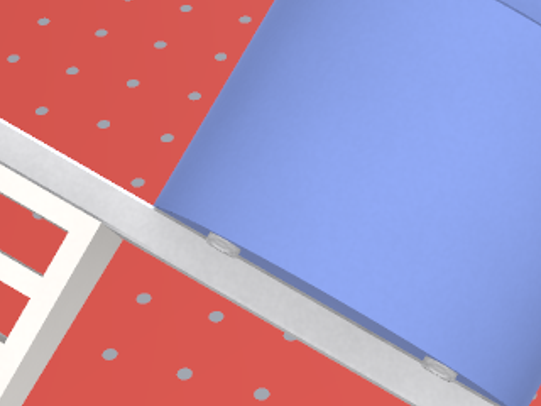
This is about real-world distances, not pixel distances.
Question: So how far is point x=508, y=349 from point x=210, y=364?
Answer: 299 mm

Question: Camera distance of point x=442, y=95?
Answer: 200 mm

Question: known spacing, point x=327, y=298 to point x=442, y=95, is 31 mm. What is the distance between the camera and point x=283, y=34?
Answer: 212 mm

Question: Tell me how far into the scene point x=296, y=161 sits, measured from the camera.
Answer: 200 mm

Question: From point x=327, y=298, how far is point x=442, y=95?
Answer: 31 mm

